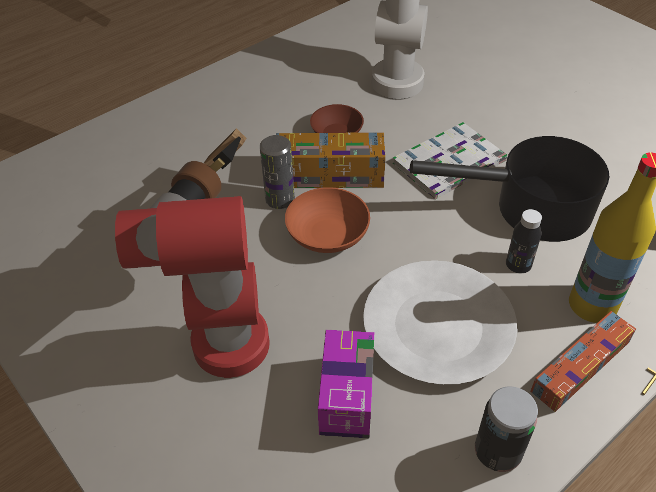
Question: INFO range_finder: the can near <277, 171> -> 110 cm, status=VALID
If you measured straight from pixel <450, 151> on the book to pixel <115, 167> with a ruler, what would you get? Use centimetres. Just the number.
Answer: 57.4

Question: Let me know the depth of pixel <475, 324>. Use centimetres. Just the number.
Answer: 100.3

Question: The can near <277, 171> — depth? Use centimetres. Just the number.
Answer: 110

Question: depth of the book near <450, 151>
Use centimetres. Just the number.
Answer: 123.3

